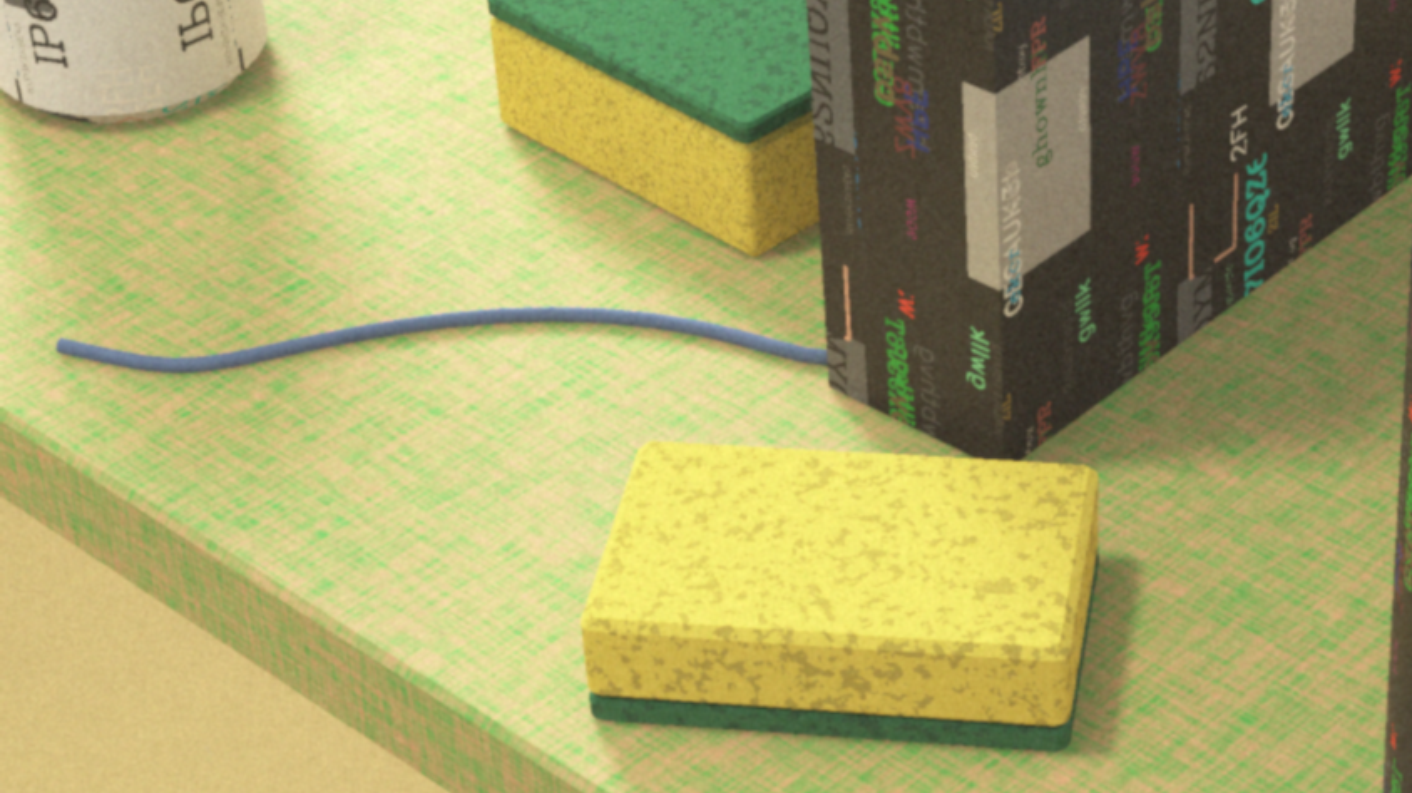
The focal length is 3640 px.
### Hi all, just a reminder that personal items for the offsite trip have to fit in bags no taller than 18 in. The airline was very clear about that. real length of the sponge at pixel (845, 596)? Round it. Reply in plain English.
The true length of the sponge at pixel (845, 596), not its pixel size, is 4 in.

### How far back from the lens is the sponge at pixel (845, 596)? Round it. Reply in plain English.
The sponge at pixel (845, 596) is at a depth of 29 in.

